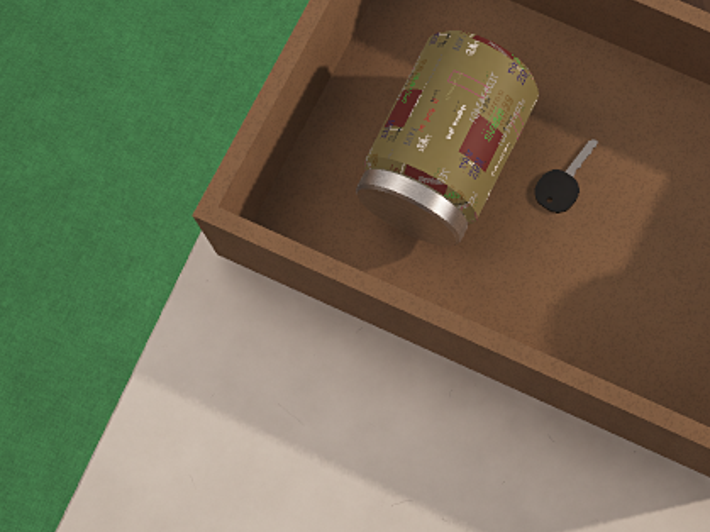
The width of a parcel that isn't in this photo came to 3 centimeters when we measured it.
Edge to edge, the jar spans 8 centimeters.
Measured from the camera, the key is 105 centimeters away.
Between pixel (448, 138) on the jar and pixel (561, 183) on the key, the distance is 10 centimeters.
